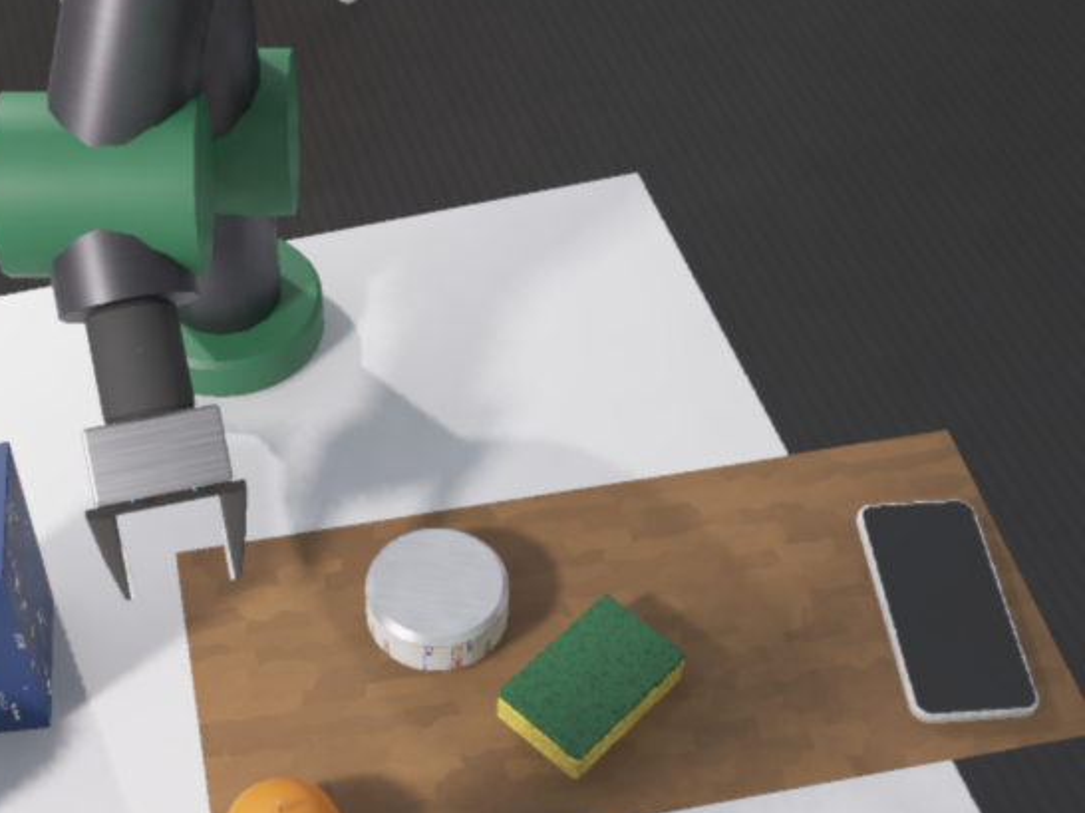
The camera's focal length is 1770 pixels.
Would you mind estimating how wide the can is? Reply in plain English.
I'd say 8.3 centimetres.

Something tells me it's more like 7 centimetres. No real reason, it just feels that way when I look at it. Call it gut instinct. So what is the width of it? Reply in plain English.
The can: about 8.3 centimetres.

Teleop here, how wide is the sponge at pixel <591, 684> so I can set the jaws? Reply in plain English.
Around 6.5 centimetres across.

